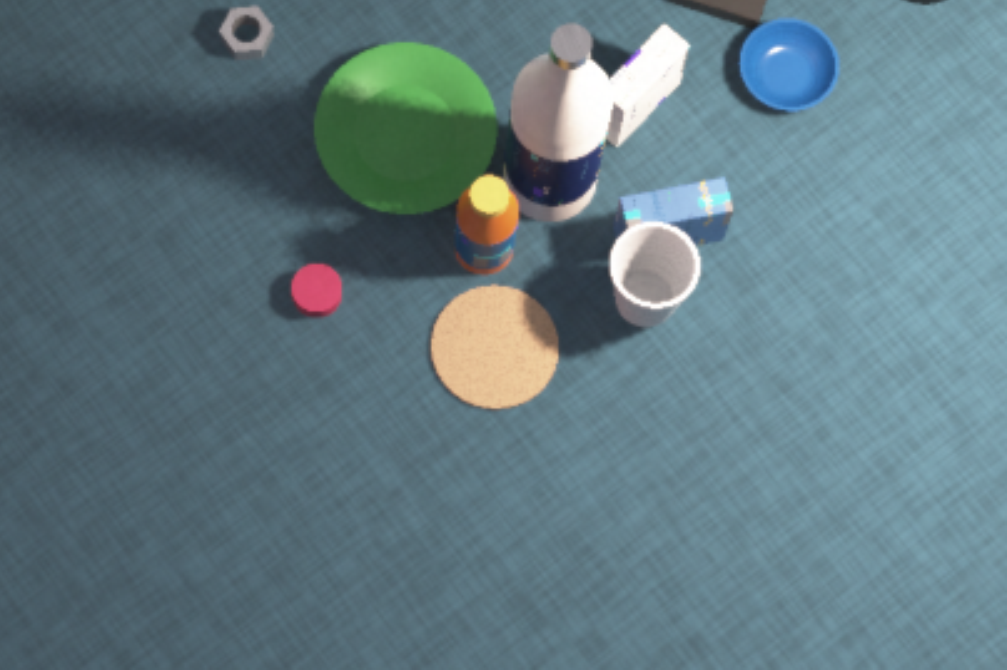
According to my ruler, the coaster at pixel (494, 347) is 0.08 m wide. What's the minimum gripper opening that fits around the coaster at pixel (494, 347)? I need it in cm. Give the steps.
Actual size ≈ 8.0 cm (given)
There's nothing to calculate: the width is 8.0 cm.
